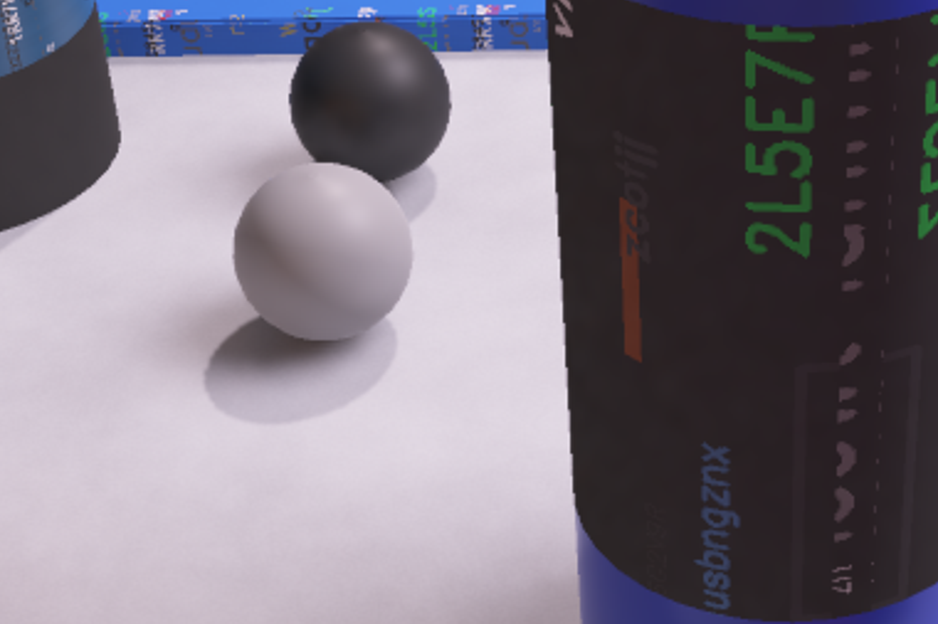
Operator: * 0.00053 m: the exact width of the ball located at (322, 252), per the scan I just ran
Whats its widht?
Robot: Roughly 0.038 m. The 0.00053 m figure must have the wrong number or unit.
